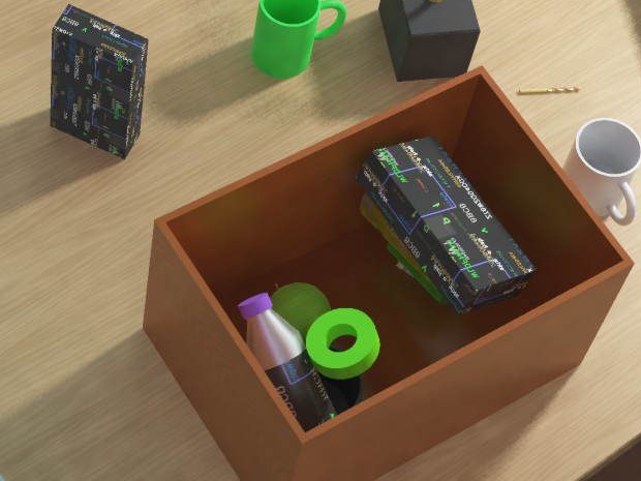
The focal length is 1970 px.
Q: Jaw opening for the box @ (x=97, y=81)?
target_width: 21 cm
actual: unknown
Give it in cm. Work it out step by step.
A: Distance from the camera ≈ 204.3 cm
Edges: (50, 77), (144, 86)
Size in the image = sqrt((144 - 50)^2 + (86 - 77)^2) = 94 px
Physical size = distance from the camera * size in the image / focal length = 204.3 * 94 / 1970 = 9.7 cm
